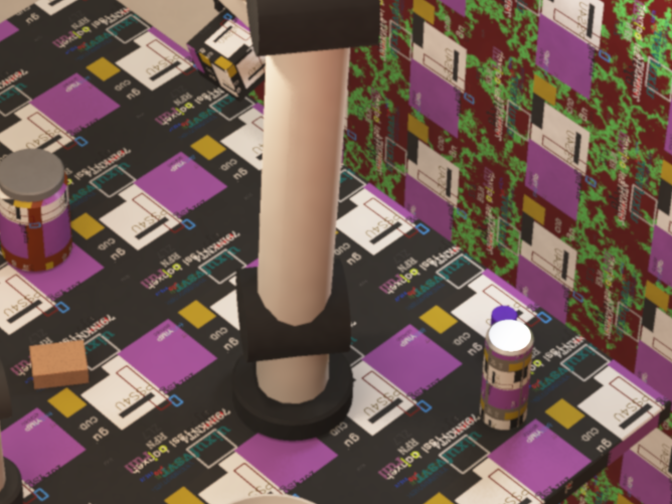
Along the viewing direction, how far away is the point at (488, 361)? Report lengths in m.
Maybe 3.13 metres.
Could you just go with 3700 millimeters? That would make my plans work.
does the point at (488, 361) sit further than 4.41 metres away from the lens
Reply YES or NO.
NO
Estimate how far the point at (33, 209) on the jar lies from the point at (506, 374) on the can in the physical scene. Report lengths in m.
I'd say 0.59 metres.
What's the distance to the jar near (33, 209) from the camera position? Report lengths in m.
3.28 metres or so.
